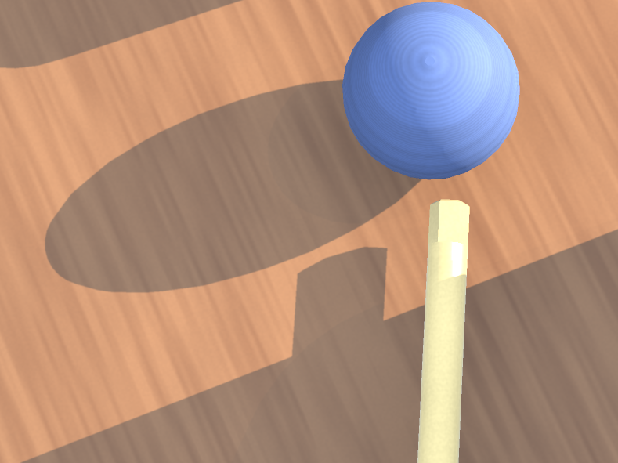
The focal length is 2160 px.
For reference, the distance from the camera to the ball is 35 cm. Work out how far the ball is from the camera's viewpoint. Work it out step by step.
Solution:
Distance from the camera ≈ 35.0 cm, as given
Answer: 35.0 cm
